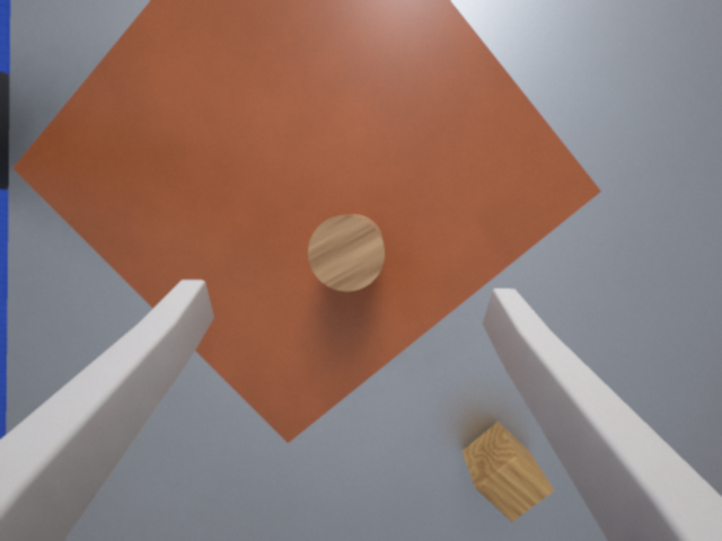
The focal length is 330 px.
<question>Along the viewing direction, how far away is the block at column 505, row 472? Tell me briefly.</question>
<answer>202 millimeters.</answer>
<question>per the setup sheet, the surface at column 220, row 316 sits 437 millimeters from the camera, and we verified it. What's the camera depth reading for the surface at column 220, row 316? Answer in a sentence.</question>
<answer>It's 437 millimeters away.</answer>
